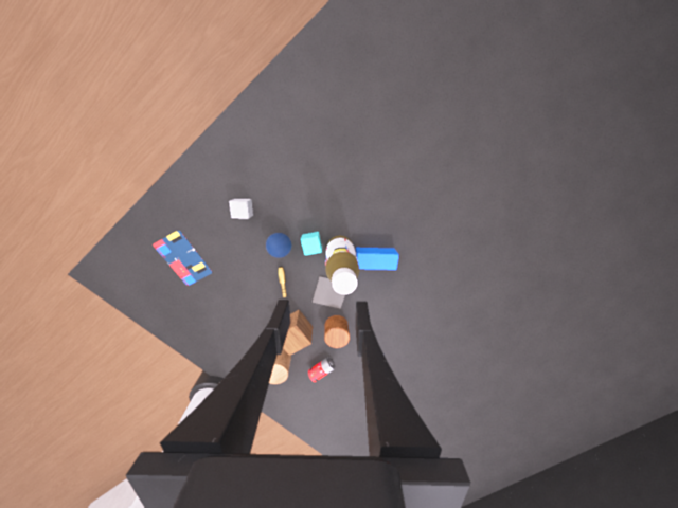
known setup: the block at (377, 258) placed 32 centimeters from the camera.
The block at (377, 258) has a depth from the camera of 32 centimeters.
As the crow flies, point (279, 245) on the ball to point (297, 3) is 72.9 centimeters.
